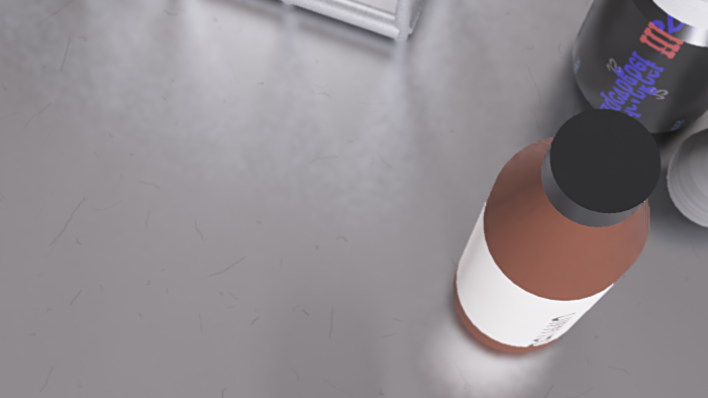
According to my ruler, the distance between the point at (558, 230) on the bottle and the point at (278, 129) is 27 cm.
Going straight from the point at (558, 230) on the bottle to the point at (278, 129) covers 27 cm.
